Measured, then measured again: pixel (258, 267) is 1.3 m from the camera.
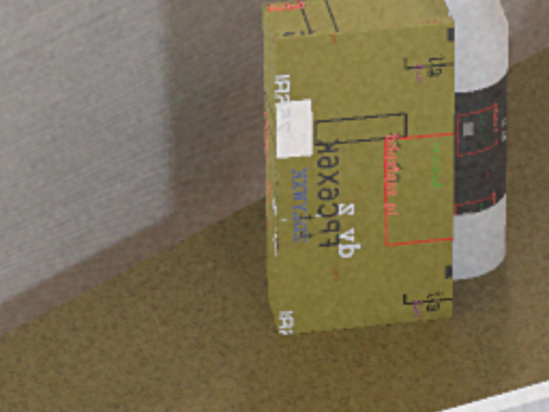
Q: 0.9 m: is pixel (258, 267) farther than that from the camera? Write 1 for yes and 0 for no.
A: 1
